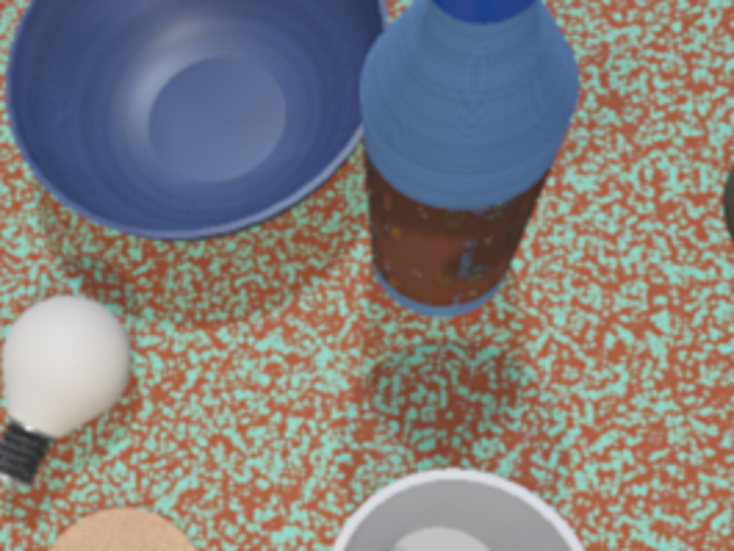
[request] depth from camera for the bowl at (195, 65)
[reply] 426 mm.
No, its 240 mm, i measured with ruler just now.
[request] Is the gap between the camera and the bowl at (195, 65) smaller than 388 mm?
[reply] Yes.
